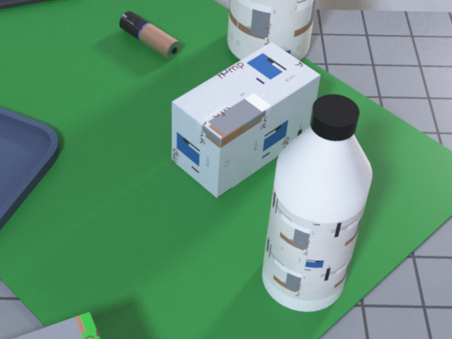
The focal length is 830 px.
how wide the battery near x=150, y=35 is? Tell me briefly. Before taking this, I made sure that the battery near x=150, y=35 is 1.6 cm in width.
1.6 cm, as you mentioned.

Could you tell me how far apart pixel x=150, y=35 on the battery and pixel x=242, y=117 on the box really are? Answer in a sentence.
I get 15.7 cm.

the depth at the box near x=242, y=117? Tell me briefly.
53.4 cm from the camera.

